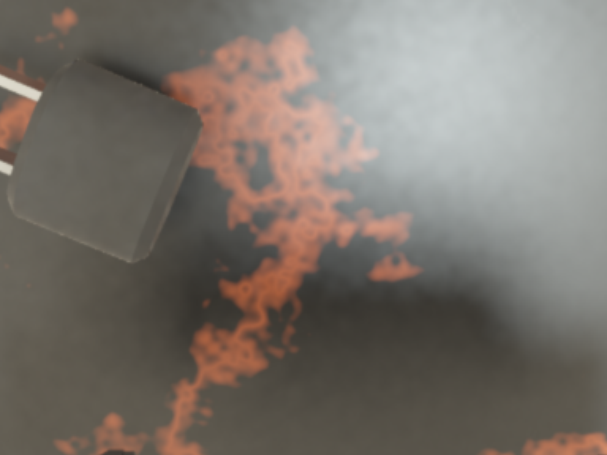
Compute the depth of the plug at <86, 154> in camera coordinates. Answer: roughly 4.3 inches
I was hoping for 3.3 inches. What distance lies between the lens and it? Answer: roughly 4.3 inches
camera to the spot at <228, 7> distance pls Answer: roughly 4.8 inches
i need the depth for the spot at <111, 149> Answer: roughly 4.3 inches
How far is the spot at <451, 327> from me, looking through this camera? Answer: roughly 5.5 inches
